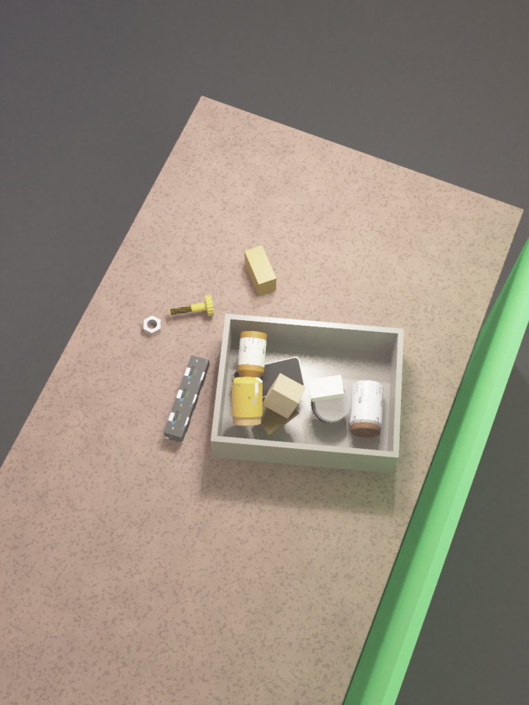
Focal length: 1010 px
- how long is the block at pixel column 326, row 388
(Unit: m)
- It comes to about 0.07 m.
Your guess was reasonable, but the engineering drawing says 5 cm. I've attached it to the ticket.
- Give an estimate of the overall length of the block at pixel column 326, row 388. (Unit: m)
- You said it's 0.05 m.
